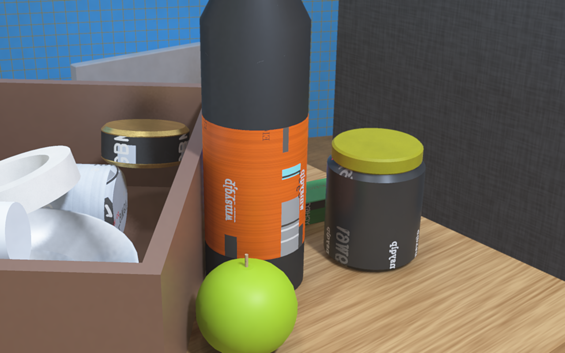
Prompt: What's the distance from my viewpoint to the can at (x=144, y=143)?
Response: ~72.8 centimetres.

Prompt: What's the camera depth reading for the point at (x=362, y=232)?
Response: ~70 centimetres.

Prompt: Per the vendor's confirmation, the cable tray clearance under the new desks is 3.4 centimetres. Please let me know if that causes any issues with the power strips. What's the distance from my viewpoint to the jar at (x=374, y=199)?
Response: ~68.5 centimetres.

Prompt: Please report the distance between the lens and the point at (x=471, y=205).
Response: ~120.2 centimetres.

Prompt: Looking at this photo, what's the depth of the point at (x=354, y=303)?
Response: ~67.2 centimetres.

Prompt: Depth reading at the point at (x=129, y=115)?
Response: ~84.6 centimetres.

